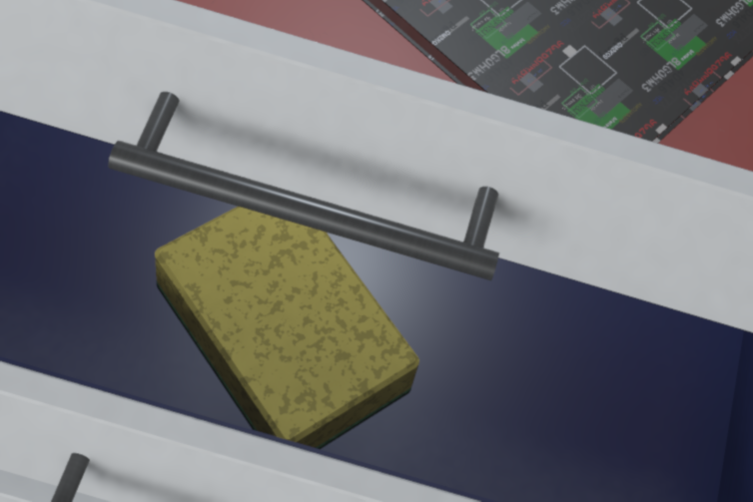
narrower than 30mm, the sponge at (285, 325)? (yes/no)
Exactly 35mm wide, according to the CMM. no
